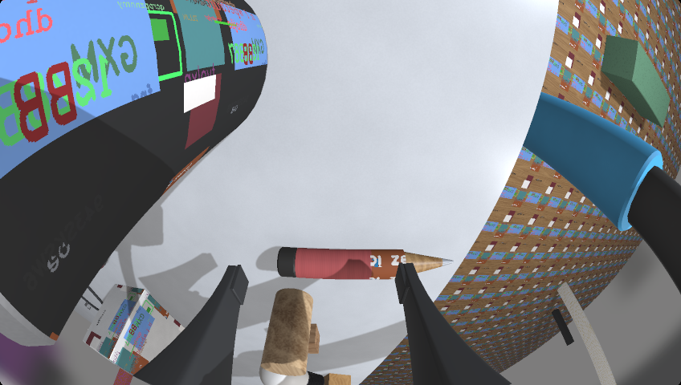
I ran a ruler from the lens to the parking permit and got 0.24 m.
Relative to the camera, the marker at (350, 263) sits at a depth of 0.13 m.
